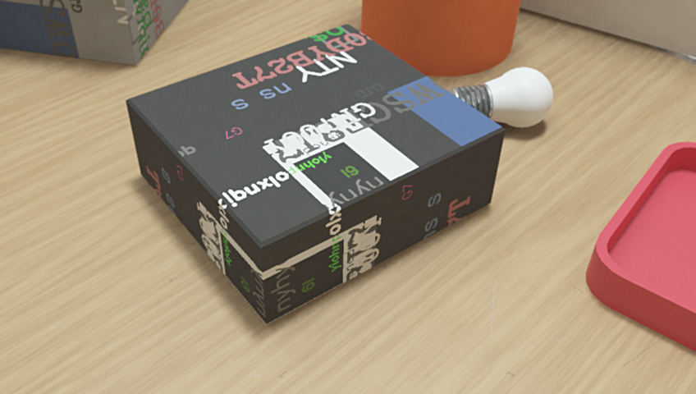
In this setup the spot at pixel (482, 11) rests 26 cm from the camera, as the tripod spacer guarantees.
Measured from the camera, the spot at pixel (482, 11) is 26 cm away.
